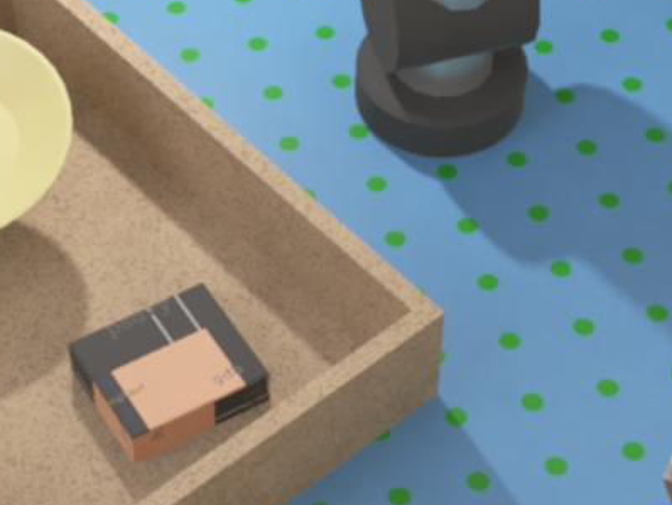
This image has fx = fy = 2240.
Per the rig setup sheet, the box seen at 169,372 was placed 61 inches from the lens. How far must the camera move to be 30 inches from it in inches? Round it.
31 inches

